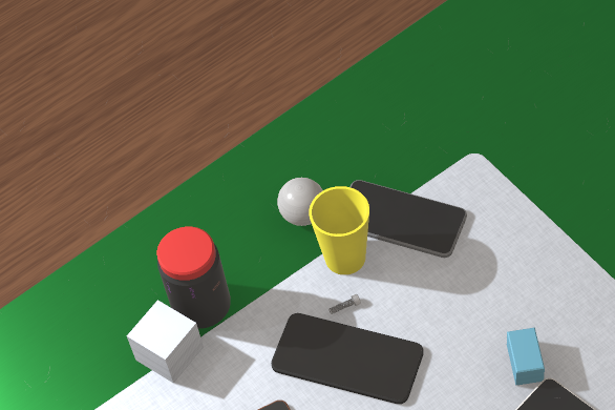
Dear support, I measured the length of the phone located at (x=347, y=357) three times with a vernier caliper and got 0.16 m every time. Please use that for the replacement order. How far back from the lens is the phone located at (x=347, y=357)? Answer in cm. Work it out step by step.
Physical size = 16.0 cm (as stated)
Endpoints: (280, 340), (416, 375)
Size in pixels = sqrt((416 - 280)^2 + (375 - 340)^2) = 140 px
Focal length ≈ 1500 px
Depth = focal length * physical size / size in pixels = 1500 * 16.0 / 140 = 171.4 cm
